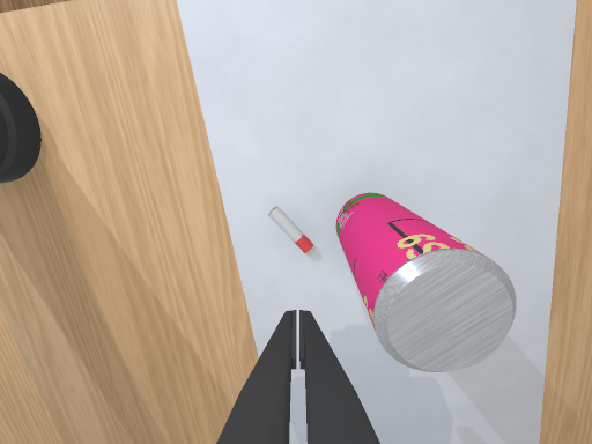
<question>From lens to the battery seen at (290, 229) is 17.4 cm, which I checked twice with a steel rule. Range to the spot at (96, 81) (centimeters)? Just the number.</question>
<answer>16.4</answer>
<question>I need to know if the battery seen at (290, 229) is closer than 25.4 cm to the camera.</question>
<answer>yes</answer>
